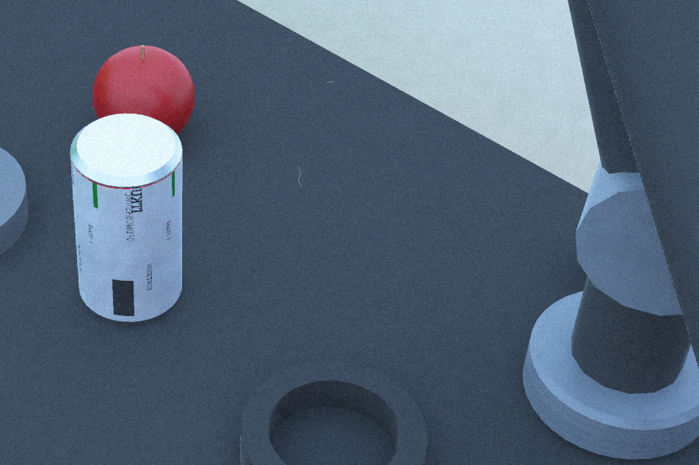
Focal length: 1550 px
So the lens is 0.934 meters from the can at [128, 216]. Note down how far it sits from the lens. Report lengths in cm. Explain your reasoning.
Depth ≈ 93.4 cm (as stated)
Answer: 93.4 cm
